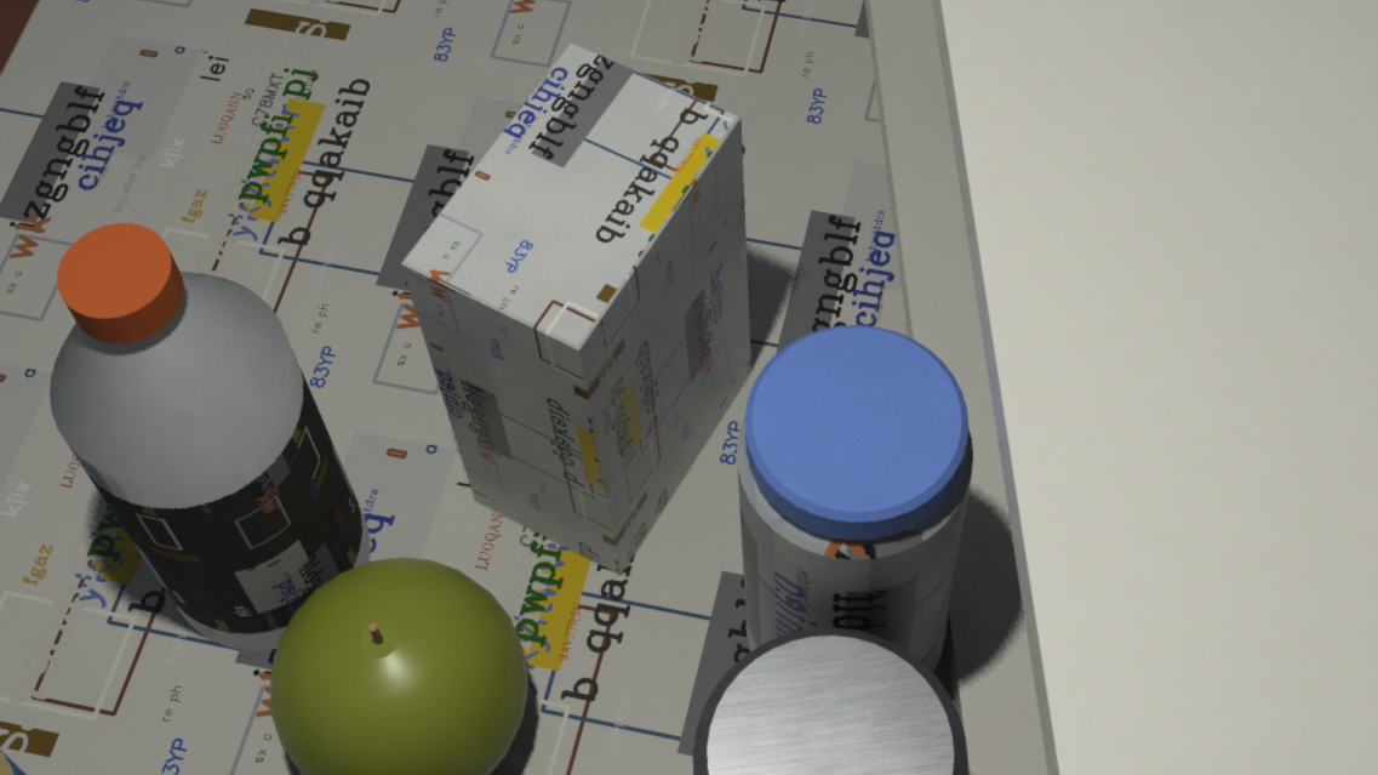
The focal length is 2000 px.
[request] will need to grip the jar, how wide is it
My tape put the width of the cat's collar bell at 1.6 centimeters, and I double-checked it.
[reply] ~6.2 centimeters
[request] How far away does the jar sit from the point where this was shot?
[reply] ~52.9 centimeters
